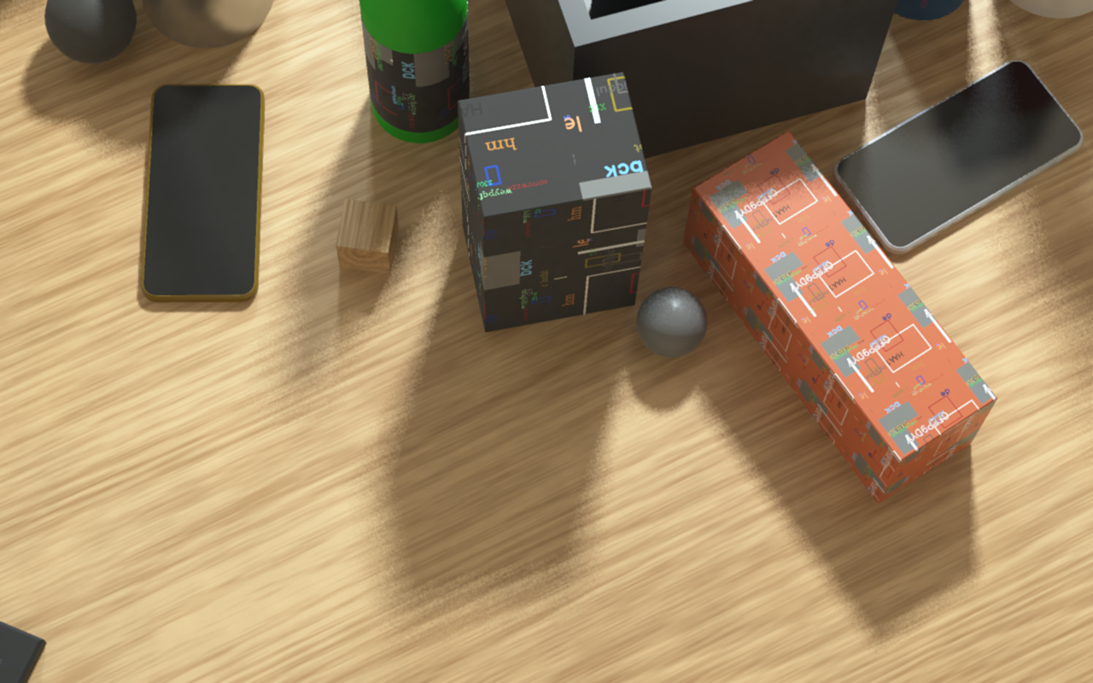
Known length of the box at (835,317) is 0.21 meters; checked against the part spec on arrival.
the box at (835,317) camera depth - 1.27 meters.
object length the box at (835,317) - 0.21 meters.
